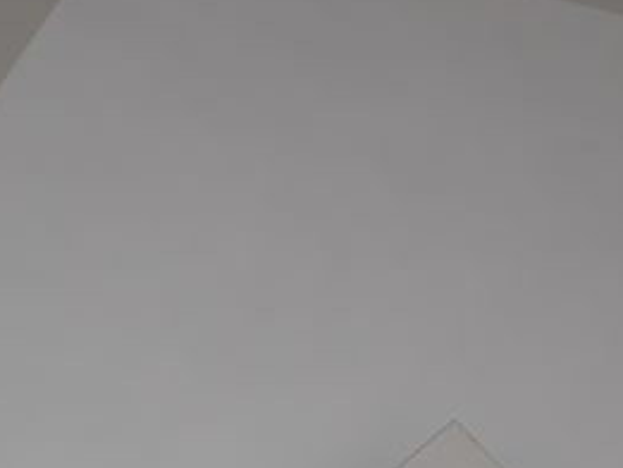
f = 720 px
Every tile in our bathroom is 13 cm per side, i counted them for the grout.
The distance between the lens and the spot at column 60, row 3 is 44 cm.
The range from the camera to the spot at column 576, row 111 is 44 cm.
